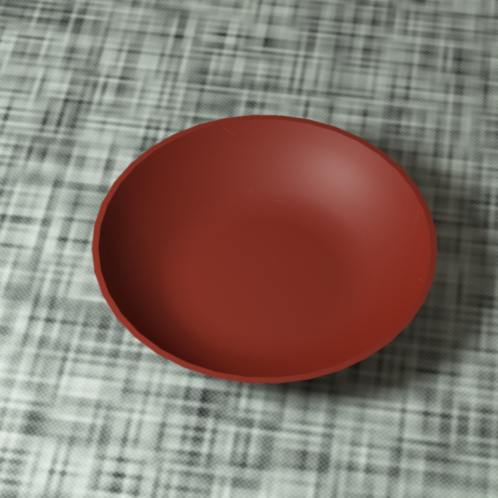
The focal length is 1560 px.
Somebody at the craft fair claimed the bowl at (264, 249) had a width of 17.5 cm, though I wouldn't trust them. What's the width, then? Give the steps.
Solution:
Depth ≈ 71.3 cm
Endpoints: (91, 249), (437, 249)
Size in pixels = 437 - 91 = 346 px
Physical size = depth · size in pixels / focal length = 71.3 · 346 / 1560 = 15.8 cm
